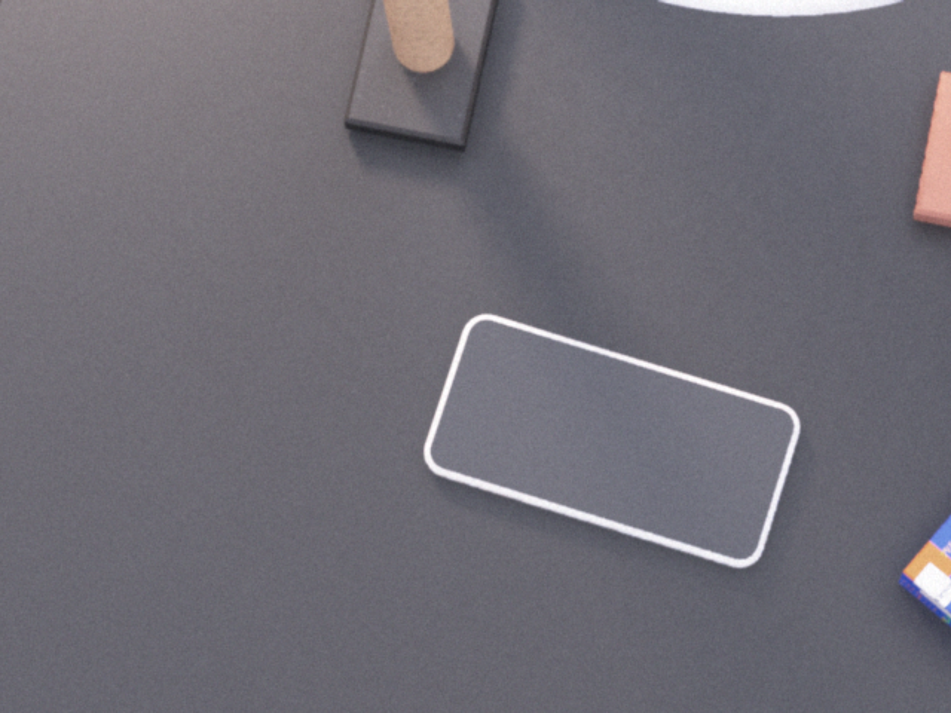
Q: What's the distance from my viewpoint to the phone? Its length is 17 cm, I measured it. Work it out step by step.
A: Real size: about 17.0 cm (from the question)
Endpoints: (445, 388), (778, 492)
Size in pixels = sqrt((778 - 445)^2 + (492 - 388)^2) = 349 px
Focal length: about 3520 px
Depth = focal length * real size / size in pixels = 3520 * 17.0 / 349 = 171.5 cm
